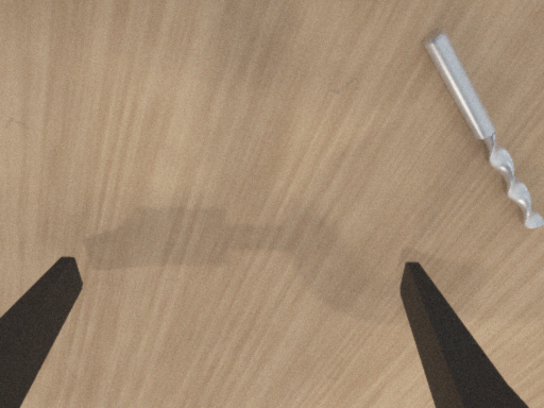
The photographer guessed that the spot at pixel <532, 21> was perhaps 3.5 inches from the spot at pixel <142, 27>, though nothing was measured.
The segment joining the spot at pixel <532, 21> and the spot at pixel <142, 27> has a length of 3.2 inches.
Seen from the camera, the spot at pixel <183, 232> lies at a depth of 4.8 inches.
